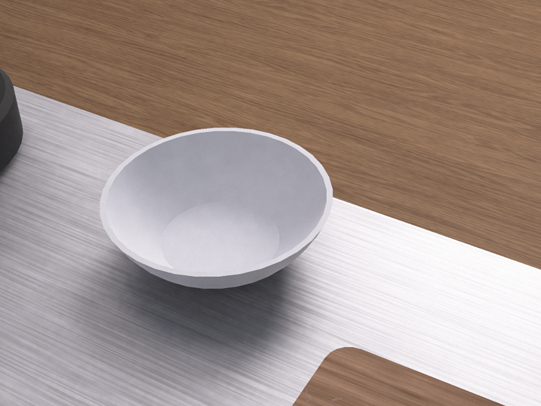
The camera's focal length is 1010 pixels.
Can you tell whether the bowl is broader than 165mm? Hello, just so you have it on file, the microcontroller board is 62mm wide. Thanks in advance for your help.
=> no
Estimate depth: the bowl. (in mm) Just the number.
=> 531
